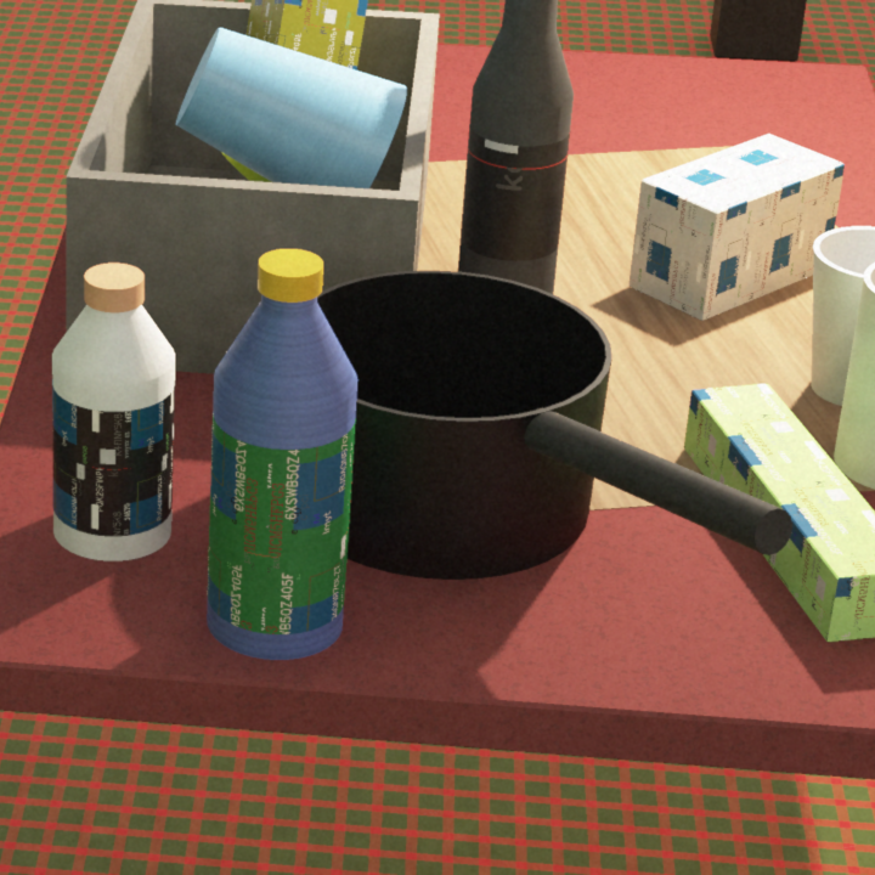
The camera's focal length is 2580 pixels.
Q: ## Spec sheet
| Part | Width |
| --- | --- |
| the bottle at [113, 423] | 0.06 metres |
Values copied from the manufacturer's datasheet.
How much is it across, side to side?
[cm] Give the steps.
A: True size = 6.0 cm (as stated)
Answer: 6.0 cm
